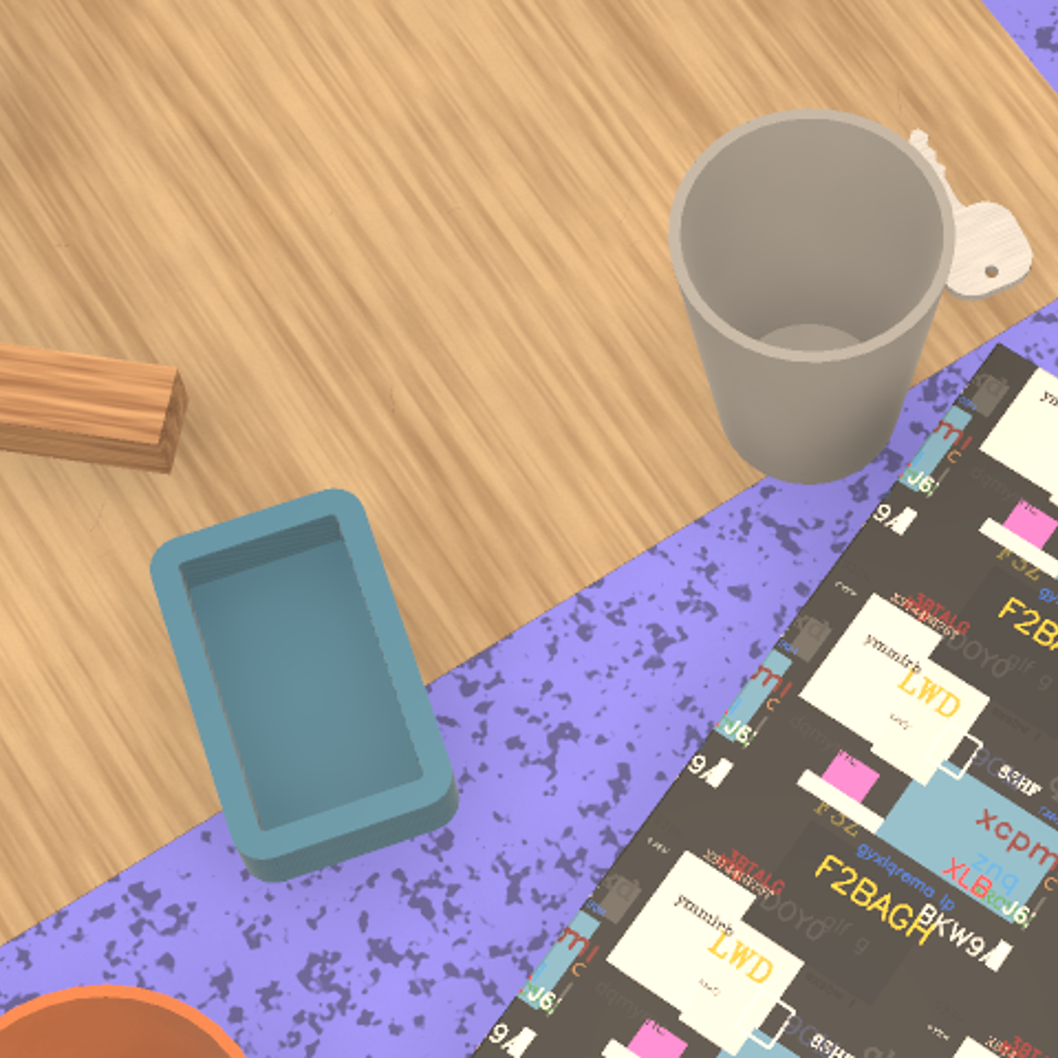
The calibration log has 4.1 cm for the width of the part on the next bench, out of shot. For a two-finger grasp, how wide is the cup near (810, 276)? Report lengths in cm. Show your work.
Distance ≈ 83.1 cm
Opposite edges: (692, 330), (954, 251)
Apparent span = √((954 - 692)² + (330 - 251)²) = 274 px
Focal length ≈ 3270 px
Physical span = distance · apparent span / focal length = 83.1 · 274 / 3270 = 7.0 cm
